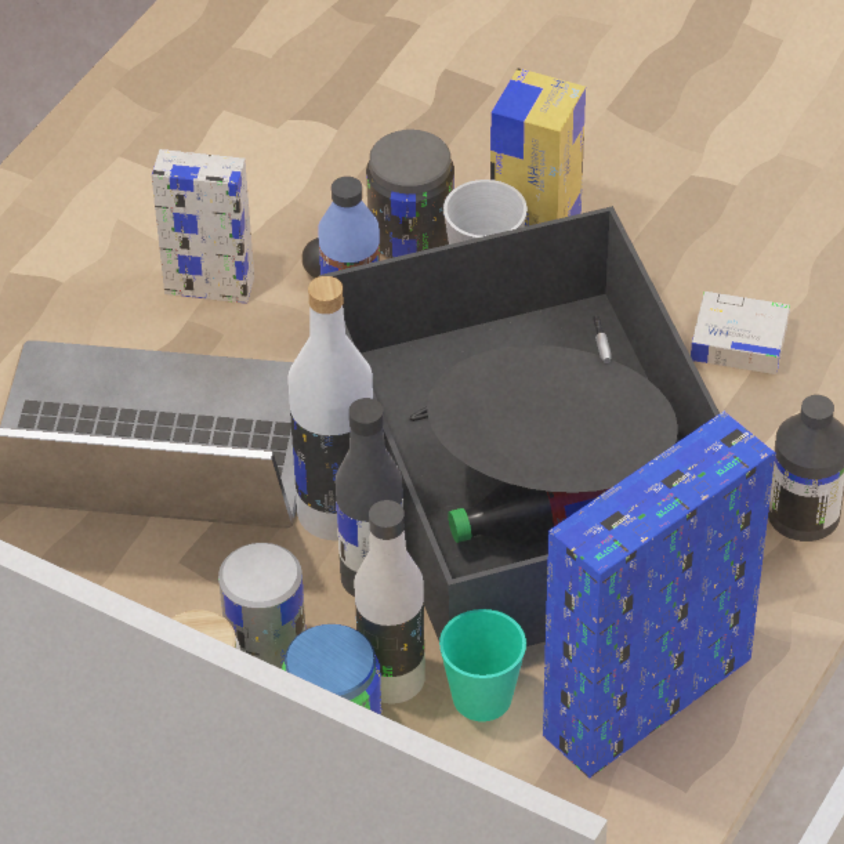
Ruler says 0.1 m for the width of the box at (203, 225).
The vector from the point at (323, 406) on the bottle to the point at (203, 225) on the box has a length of 0.4 m.
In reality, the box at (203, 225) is 0.1 m wide.
